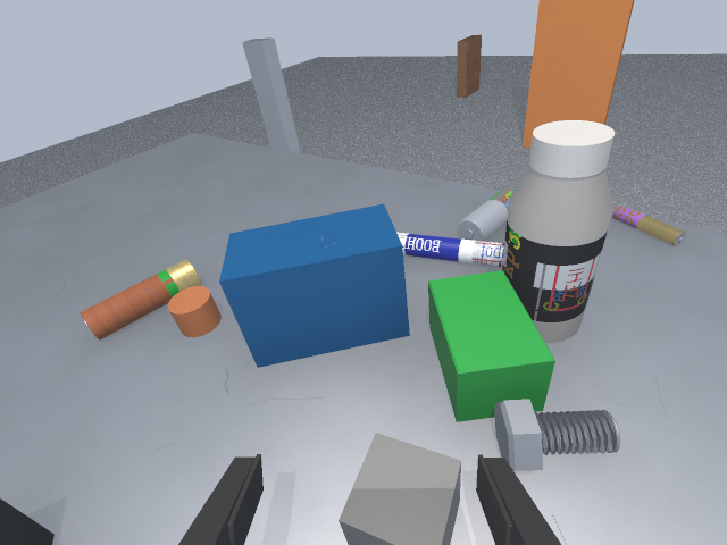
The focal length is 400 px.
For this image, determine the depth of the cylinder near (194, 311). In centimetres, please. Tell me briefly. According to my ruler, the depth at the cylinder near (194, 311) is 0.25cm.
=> It looks closer to 23.4cm, so I'd double-check that 0.25cm.
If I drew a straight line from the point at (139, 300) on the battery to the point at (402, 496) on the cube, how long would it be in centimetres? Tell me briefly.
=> Roughly 21cm.
